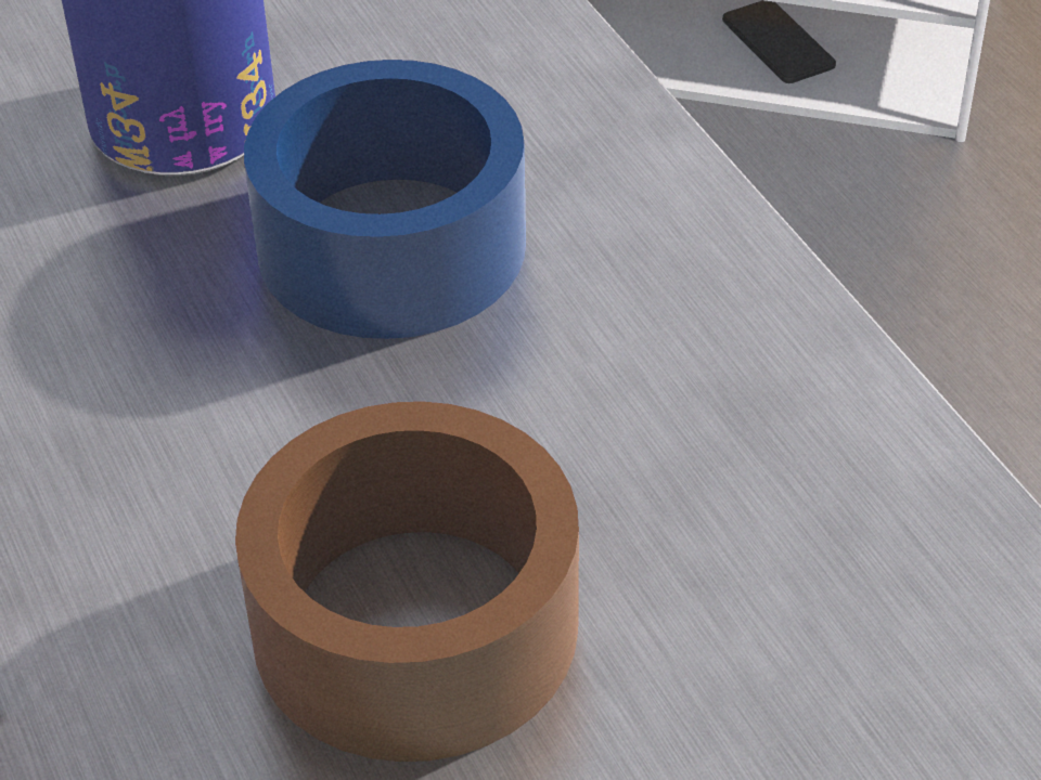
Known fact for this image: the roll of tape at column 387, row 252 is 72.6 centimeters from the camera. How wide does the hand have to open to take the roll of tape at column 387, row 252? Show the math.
Depth = 72.6 cm (from the question)
Opposite edges: (249, 201), (523, 196)
Size in the image = sqrt((523 - 249)**2 + (201 - 196)**2) = 274 px
Focal length ~ 2070 px
Actual size = depth * size in the image / focal length = 72.6 * 274 / 2070 = 9.6 cm
